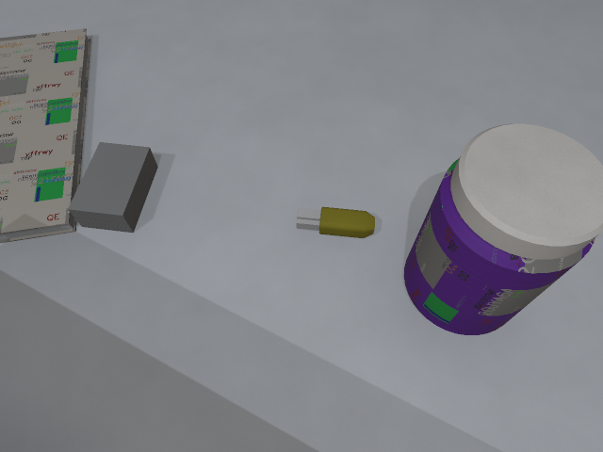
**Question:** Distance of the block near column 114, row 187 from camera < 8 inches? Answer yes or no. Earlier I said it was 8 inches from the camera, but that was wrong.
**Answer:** no

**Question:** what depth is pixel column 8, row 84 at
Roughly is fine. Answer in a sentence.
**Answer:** Along the camera's viewing axis, pixel column 8, row 84 is 14 inches out.

